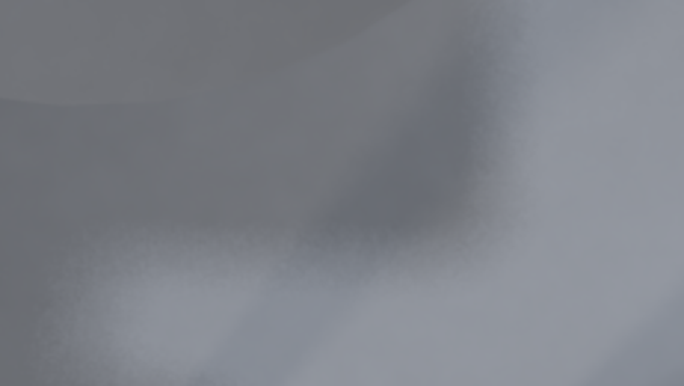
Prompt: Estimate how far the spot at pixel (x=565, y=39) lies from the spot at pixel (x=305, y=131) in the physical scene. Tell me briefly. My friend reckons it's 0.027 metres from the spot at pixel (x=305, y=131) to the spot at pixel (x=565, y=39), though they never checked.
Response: Around 0.028 metres.

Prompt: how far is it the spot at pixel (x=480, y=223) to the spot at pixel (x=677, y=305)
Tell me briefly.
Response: Looks like 0.021 metres.

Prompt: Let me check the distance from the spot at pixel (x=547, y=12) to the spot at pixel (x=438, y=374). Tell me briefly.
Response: Estimated: 0.038 metres.

